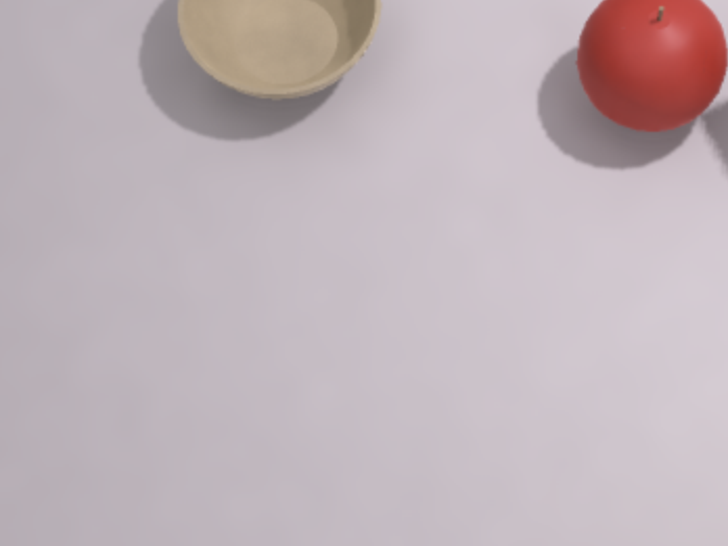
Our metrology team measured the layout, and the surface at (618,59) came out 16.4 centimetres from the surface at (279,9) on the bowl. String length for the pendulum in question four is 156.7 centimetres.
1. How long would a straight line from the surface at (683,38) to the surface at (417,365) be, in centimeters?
17.1 centimetres
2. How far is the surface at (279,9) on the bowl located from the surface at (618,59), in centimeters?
16.4 centimetres
